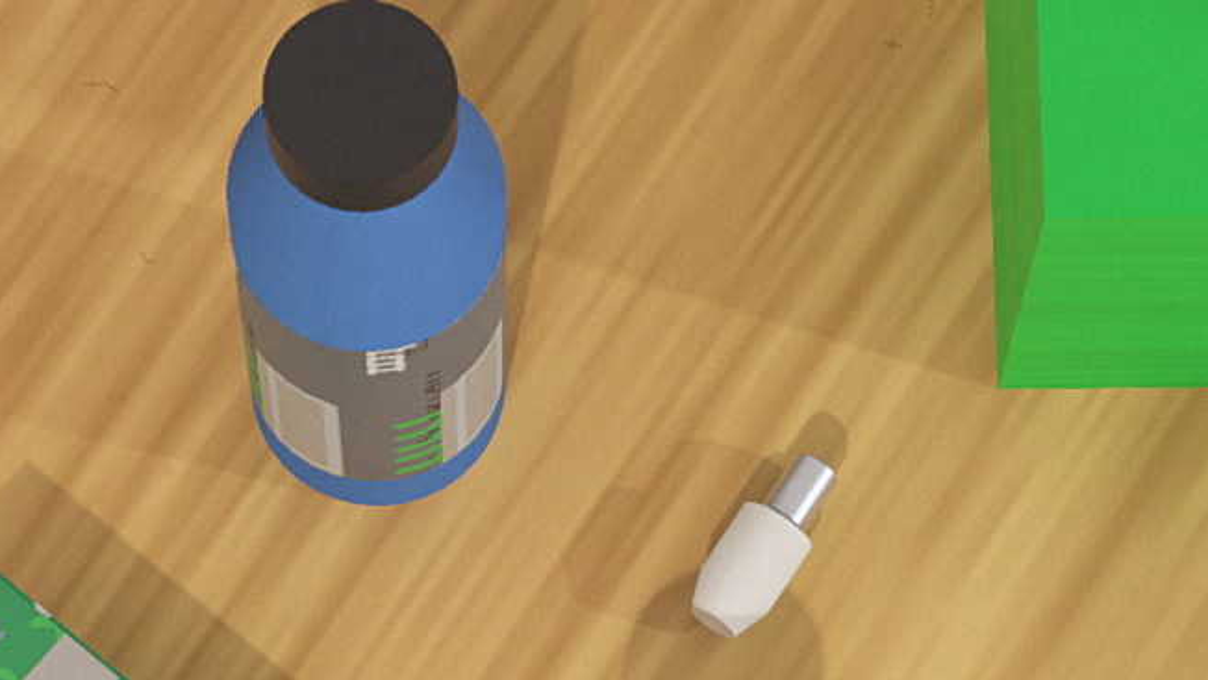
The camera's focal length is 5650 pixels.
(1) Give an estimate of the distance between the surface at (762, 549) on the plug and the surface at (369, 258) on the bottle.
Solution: 12.2 cm.
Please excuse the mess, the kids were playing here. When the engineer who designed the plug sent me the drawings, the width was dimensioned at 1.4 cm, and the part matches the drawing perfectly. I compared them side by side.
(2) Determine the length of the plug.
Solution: 3.7 cm.
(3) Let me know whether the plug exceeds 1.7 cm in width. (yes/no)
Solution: No.
